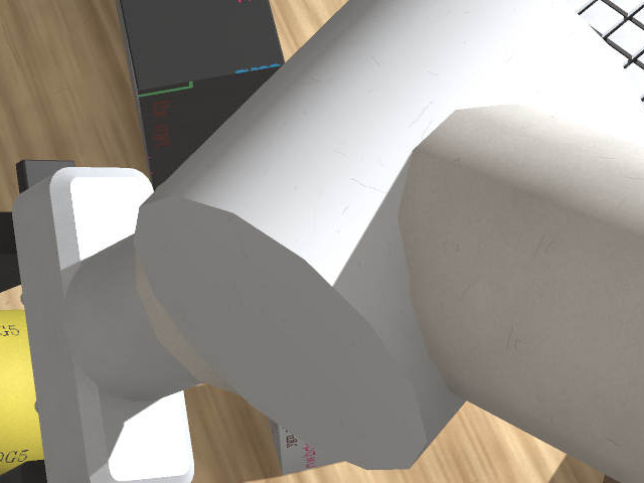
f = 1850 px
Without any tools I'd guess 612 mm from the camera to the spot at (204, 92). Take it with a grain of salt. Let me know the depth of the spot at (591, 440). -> 367 mm
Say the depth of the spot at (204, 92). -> 796 mm
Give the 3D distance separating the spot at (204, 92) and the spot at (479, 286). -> 428 mm
